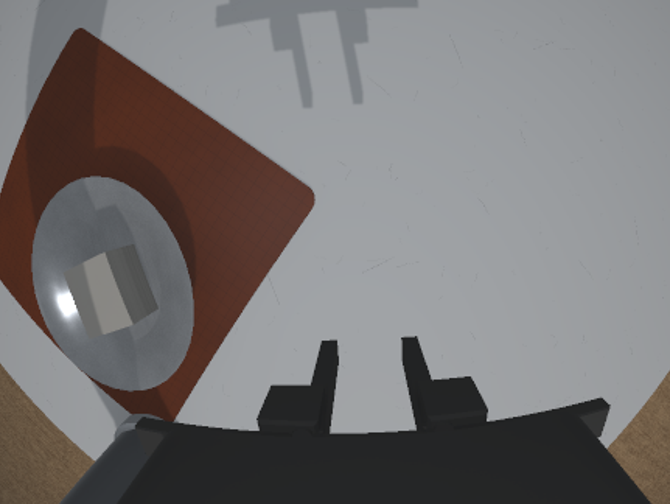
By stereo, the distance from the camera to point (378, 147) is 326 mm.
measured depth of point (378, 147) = 326 mm
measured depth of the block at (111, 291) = 304 mm
